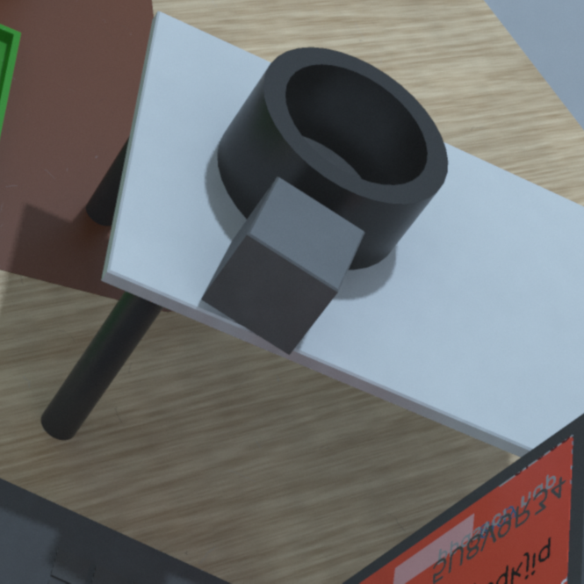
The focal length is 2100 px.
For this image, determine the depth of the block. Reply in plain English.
Approximately 898 millimeters.

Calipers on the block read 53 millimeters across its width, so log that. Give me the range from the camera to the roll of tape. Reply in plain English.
1092 millimeters.

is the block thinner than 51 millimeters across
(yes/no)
No.

